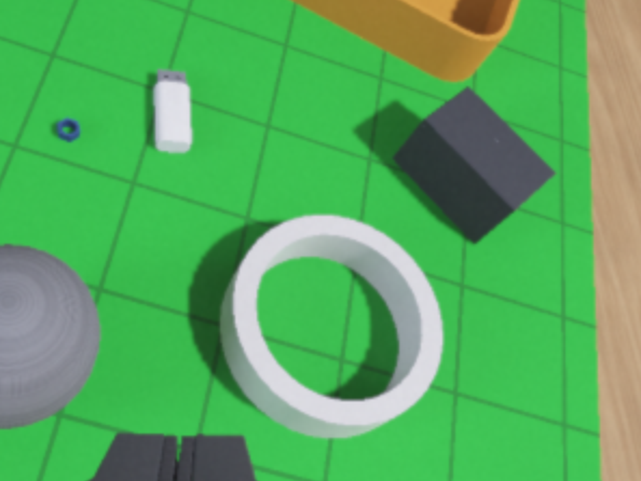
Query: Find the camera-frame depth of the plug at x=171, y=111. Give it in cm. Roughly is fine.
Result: 38
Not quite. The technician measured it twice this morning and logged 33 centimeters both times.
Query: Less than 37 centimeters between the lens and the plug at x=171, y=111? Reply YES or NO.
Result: YES
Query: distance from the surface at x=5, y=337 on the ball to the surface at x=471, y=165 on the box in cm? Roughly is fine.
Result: 20
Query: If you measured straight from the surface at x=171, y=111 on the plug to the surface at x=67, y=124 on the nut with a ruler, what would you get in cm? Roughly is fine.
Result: 4
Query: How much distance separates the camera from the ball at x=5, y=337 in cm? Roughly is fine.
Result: 22
